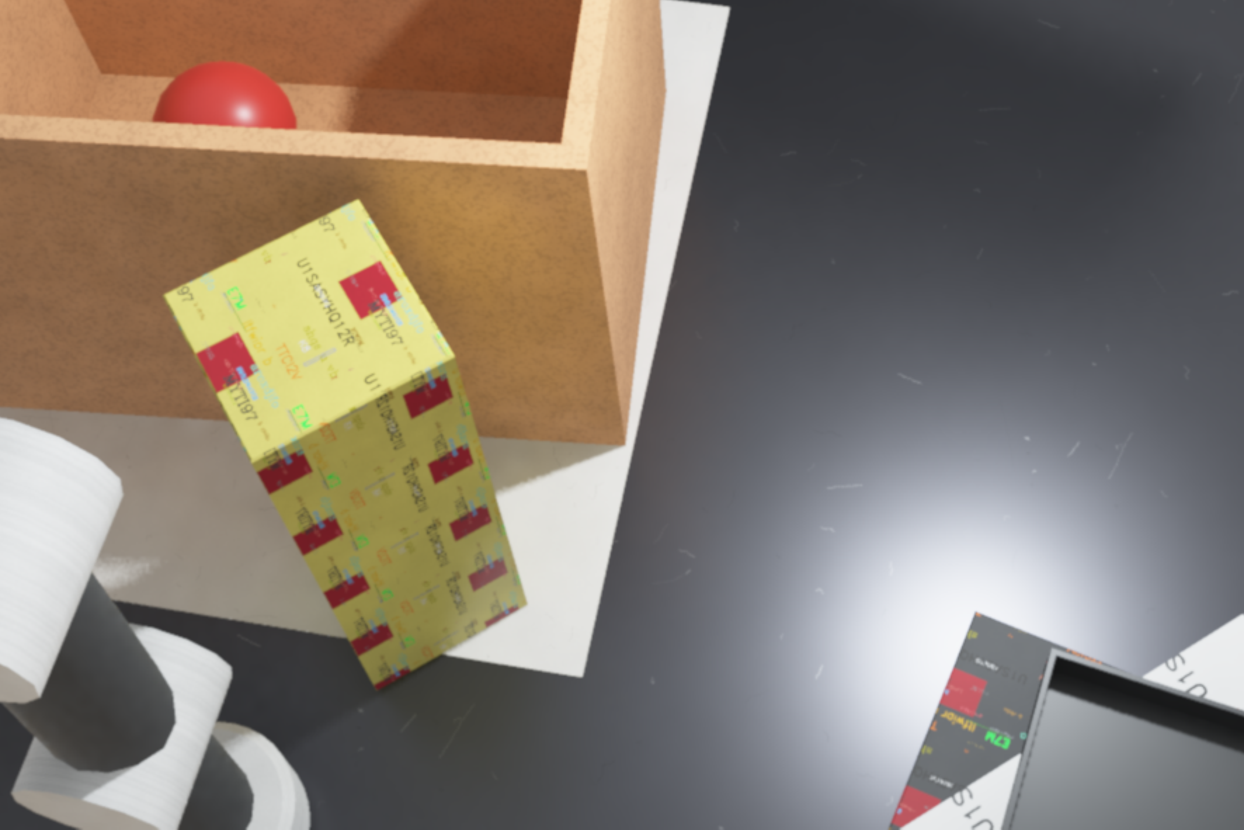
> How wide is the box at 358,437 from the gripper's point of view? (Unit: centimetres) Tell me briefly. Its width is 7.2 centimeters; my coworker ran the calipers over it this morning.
The stated value is 7.2 centimeters.
